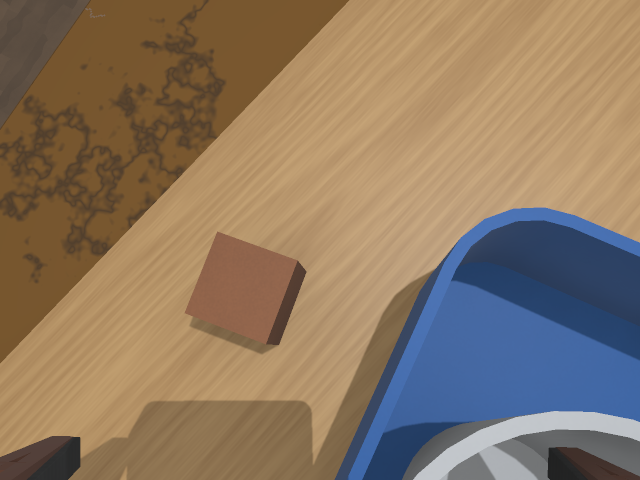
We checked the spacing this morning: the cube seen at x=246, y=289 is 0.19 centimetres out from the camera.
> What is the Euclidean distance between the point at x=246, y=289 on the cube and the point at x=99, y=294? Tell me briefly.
I get 6.1 centimetres.
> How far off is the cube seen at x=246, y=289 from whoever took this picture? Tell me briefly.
I think there's been a mix-up: it looks like 17.4 centimetres, not 0.19 centimetres.
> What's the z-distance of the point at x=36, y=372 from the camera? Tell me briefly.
Roughly 20.1 centimetres from the viewpoint.
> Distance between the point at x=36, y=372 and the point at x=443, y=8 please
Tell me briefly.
Approximately 18.6 centimetres.
